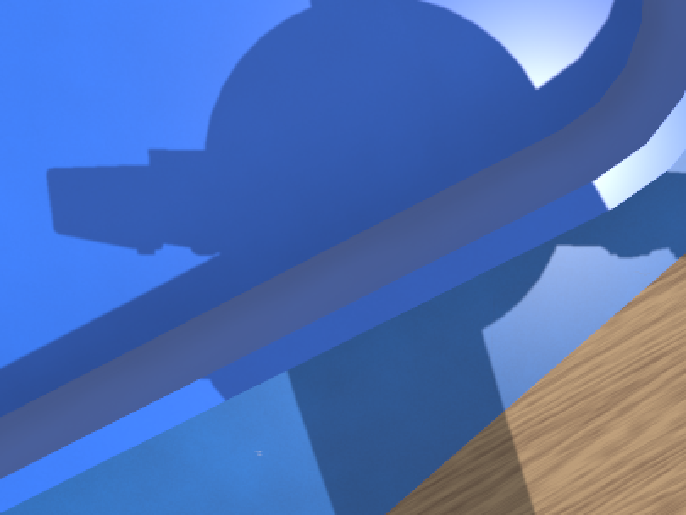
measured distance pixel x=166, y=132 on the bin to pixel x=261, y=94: 0.028 m
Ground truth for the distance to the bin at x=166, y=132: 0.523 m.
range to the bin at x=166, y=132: 0.523 m
